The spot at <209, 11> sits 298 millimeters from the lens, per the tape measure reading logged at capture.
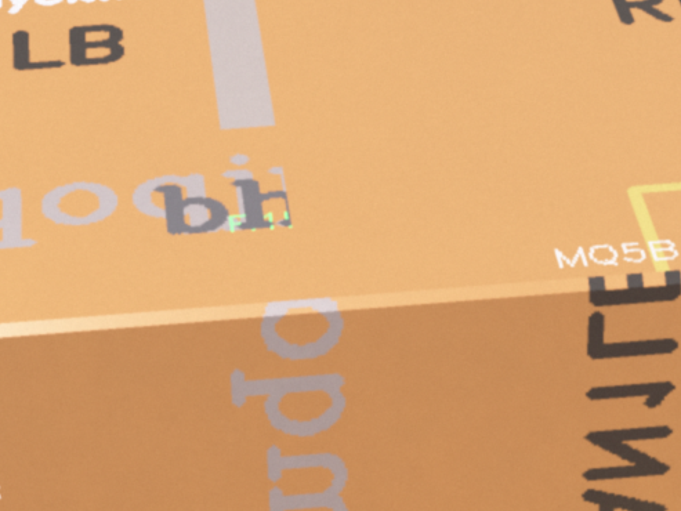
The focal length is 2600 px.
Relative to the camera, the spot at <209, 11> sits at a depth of 298 millimeters.
